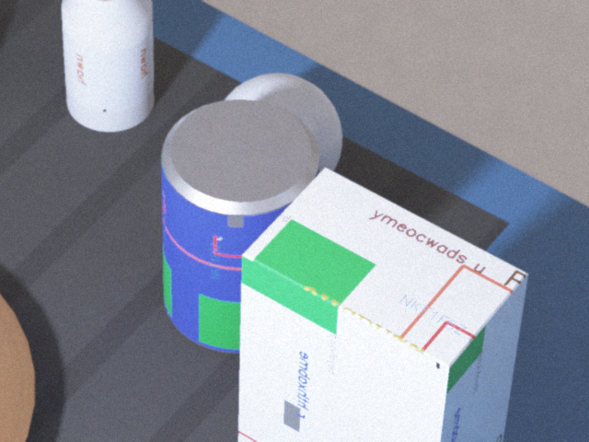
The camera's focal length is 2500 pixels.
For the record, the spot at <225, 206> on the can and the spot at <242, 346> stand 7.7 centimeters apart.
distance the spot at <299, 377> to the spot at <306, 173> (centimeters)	11.4
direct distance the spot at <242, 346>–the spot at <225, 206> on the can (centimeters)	7.7
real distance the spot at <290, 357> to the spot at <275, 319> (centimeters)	2.2
